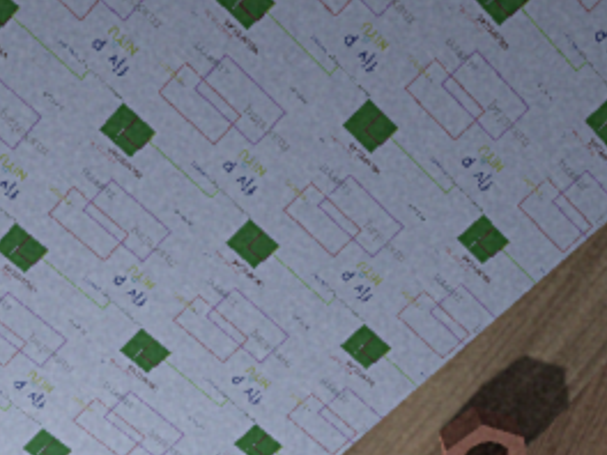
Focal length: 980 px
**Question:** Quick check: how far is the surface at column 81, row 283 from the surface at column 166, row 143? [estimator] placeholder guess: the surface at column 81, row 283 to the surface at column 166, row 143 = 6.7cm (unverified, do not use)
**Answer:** 5.3cm

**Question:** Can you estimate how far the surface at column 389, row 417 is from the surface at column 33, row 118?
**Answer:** 14.8cm

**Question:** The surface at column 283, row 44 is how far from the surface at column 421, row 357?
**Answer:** 10.9cm

